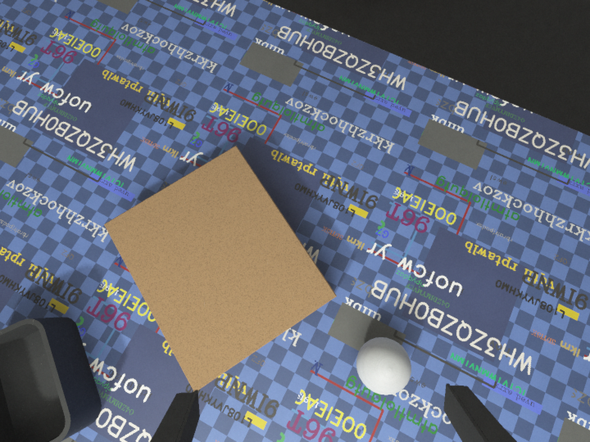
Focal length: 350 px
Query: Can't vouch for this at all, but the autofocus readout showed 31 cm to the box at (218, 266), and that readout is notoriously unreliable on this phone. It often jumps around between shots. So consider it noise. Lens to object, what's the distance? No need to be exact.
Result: About 29 cm.
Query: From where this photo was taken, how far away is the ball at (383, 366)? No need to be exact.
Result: About 26 cm.
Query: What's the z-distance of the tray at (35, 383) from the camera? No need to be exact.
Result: About 30 cm.
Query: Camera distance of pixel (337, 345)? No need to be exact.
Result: About 31 cm.
